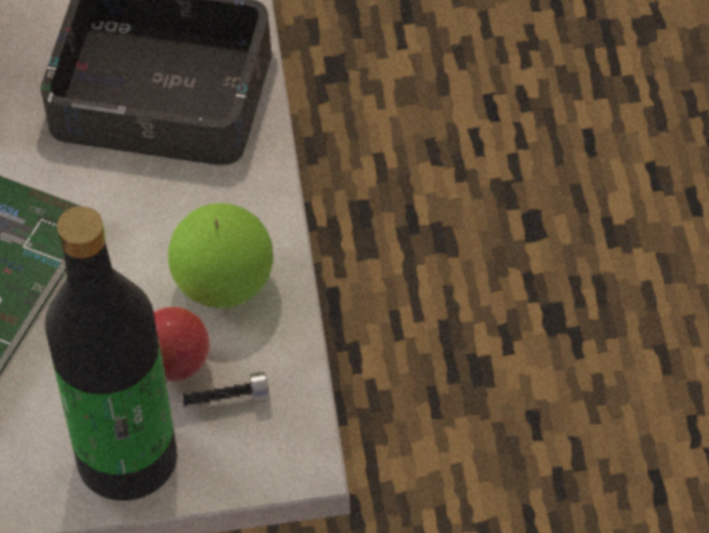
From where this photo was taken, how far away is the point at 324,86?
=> 3.41 metres
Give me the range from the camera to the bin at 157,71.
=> 2.22 metres
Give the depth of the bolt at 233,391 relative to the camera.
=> 2.03 metres
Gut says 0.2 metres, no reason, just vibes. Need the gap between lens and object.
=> 2.03 metres
